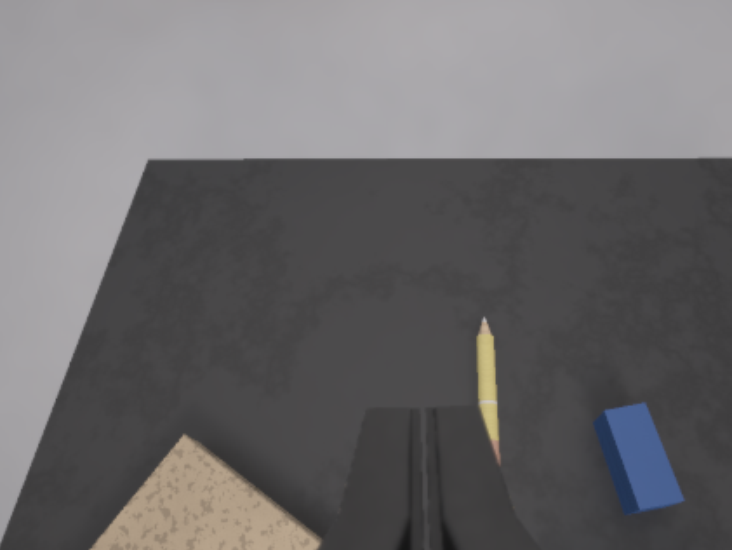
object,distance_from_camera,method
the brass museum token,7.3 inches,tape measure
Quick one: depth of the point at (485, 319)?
12.5 inches
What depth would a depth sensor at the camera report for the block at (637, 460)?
9.8 inches
